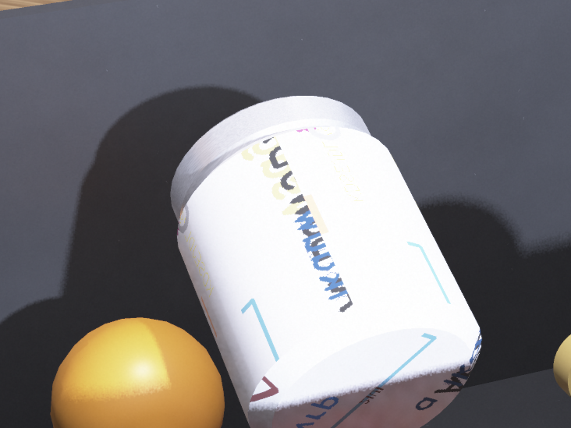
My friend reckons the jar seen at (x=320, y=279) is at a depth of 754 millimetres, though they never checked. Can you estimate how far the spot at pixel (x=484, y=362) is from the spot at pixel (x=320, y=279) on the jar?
Going straight from the spot at pixel (x=320, y=279) on the jar to the spot at pixel (x=484, y=362) covers 264 millimetres.

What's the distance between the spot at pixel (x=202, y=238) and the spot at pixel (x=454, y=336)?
The distance from the spot at pixel (x=202, y=238) to the spot at pixel (x=454, y=336) is 90 millimetres.

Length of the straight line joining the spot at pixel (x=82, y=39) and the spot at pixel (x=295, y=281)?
The spot at pixel (x=82, y=39) and the spot at pixel (x=295, y=281) are 150 millimetres apart.

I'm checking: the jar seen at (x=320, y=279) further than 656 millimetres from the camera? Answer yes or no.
no

